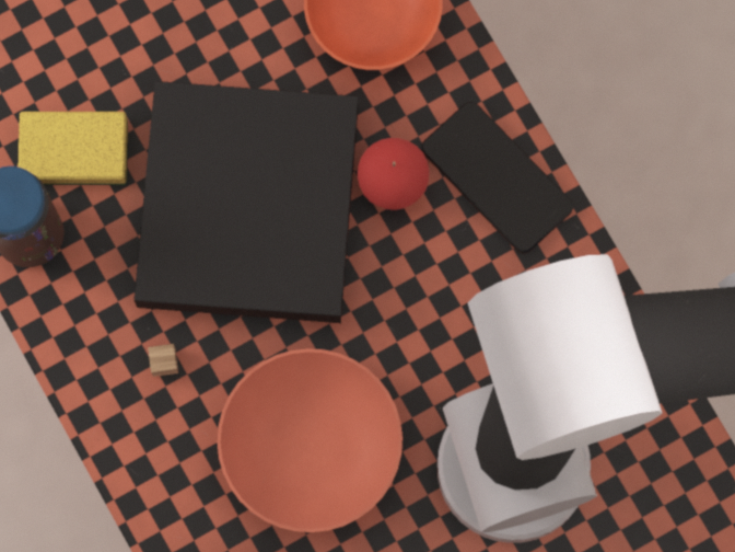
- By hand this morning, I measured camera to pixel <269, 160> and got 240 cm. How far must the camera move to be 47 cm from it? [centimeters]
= 193
